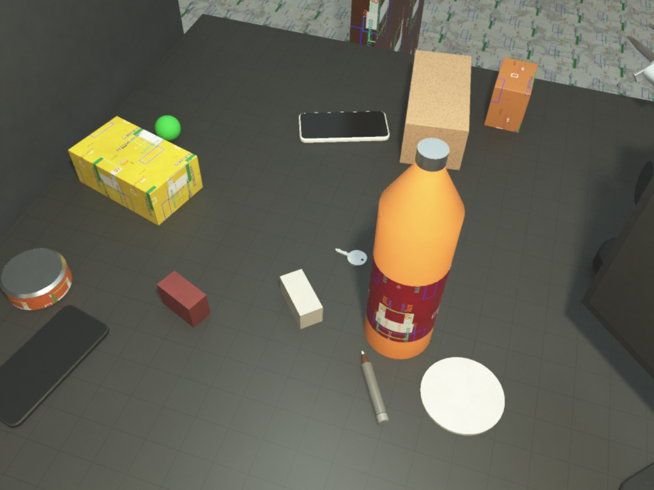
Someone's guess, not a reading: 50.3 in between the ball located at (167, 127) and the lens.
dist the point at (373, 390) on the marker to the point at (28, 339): 17.6 in
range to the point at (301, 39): 49.7 in
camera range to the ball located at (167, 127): 39.9 in
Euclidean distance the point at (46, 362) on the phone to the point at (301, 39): 32.1 in
